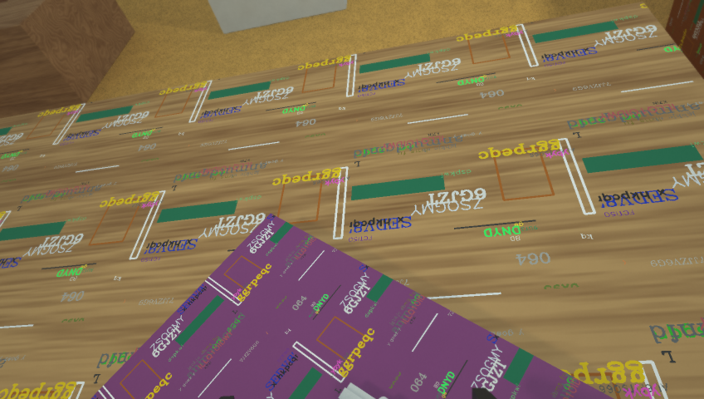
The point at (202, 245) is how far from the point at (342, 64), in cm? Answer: about 21.9 centimetres
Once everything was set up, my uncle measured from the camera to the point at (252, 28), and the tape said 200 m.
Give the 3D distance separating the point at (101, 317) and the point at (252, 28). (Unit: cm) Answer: about 193.3 centimetres
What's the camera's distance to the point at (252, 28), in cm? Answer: It looks closer to 202.3 centimetres, so I'd double-check that 200 m.
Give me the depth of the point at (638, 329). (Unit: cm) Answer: about 22 centimetres
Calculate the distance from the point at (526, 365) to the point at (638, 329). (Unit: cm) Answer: about 6.9 centimetres
